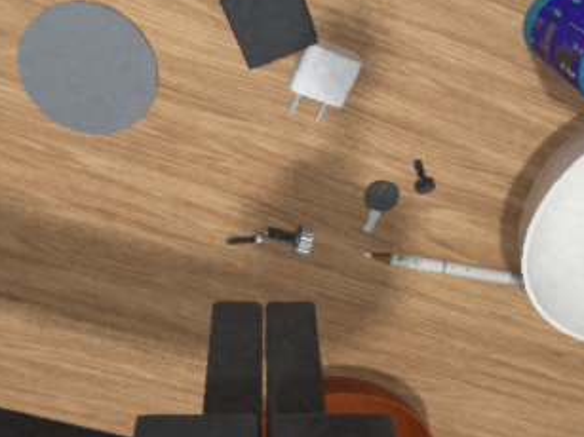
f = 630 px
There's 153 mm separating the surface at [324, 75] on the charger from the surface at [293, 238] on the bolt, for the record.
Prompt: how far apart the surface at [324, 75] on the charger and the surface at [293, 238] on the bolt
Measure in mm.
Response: 153 mm

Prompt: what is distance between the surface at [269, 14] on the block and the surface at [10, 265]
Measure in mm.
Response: 343 mm

